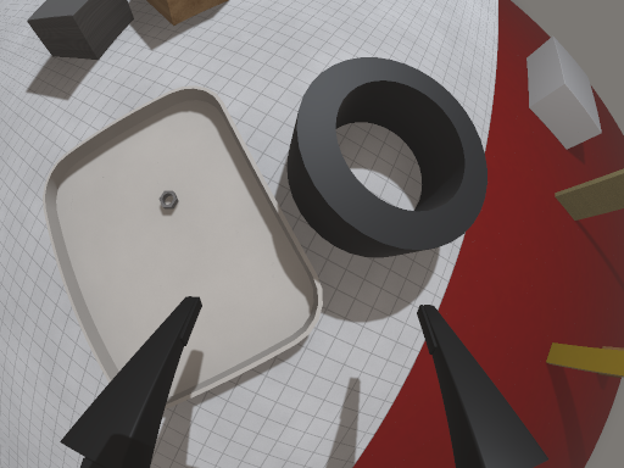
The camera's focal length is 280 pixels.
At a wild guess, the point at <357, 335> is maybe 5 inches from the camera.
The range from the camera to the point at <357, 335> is 6 inches.
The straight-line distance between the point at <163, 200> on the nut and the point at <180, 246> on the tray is 1 inch.
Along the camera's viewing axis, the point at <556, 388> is 51 inches out.
